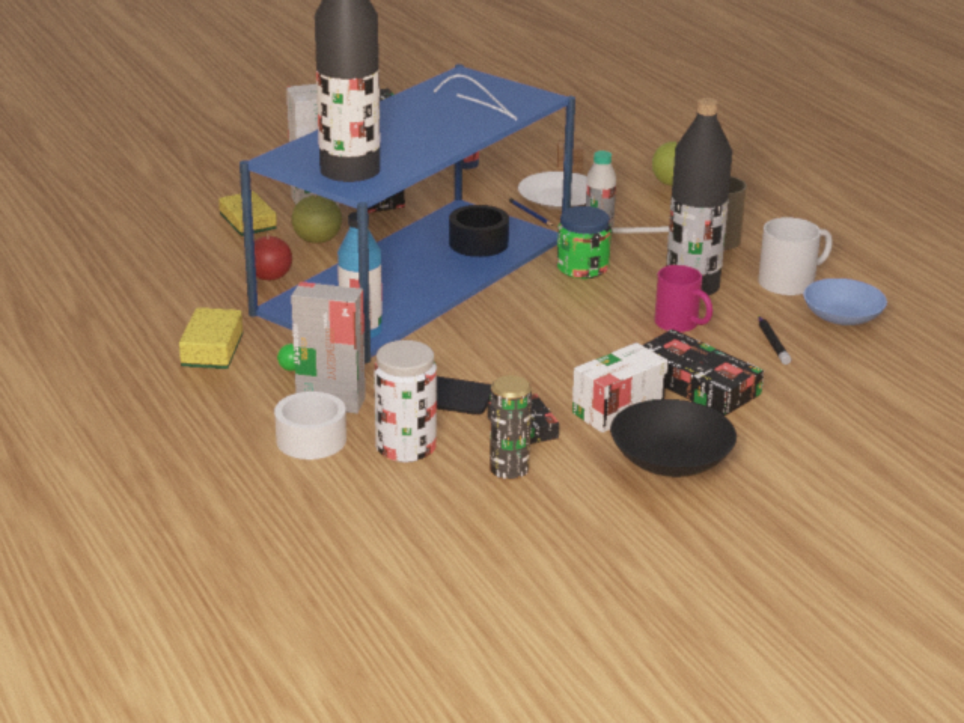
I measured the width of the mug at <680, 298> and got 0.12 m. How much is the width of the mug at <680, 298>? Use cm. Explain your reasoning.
Physical span = 12.0 cm (given)
Answer: 12.0 cm
